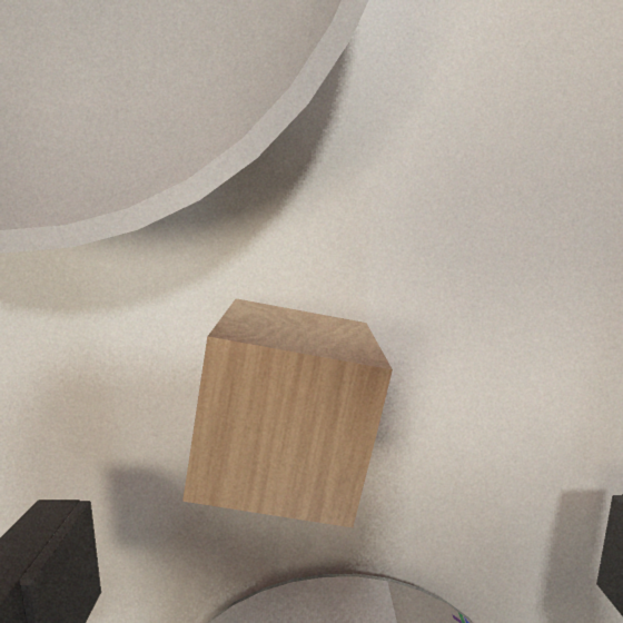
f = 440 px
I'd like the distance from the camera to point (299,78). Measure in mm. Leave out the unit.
55
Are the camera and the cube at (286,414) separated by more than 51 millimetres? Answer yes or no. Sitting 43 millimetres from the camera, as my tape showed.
No
